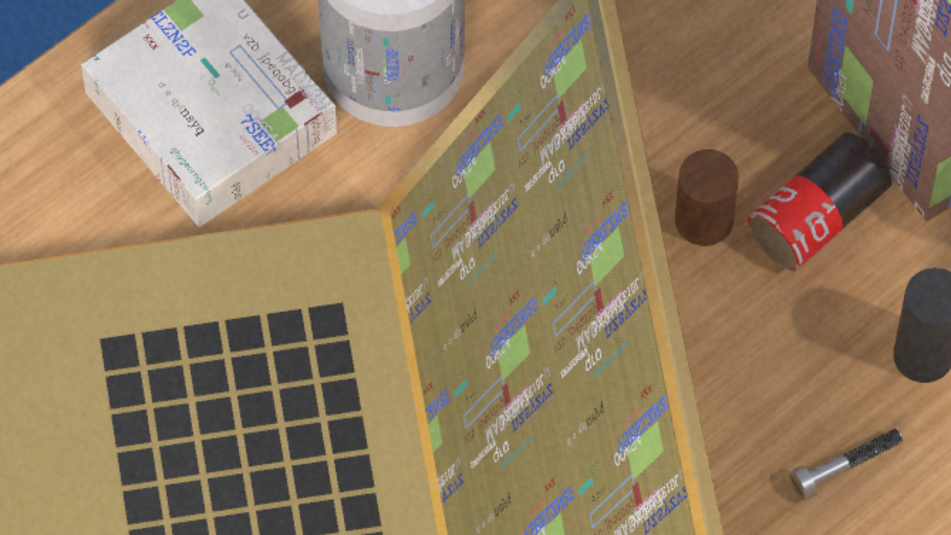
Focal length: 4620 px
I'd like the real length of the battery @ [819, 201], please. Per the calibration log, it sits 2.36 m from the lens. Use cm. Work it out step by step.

Distance from the camera = 236.0 cm (your figure)
Edges: (763, 251), (876, 151)
Span in the image = sqrt((876 - 763)^2 + (251 - 151)^2) = 151 px
True span = distance from the camera * span in the image / focal length = 236.0 * 151 / 4620 = 7.7 cm
